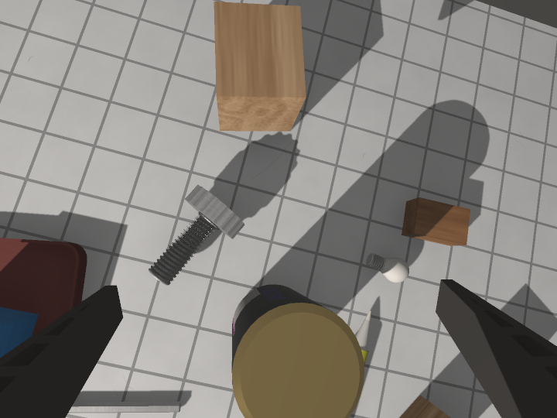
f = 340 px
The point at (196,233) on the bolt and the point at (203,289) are 5.4 cm apart.
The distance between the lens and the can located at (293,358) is 16.4 cm.
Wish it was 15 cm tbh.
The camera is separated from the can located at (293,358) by 16.4 cm.
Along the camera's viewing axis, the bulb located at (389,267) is 28.5 cm out.
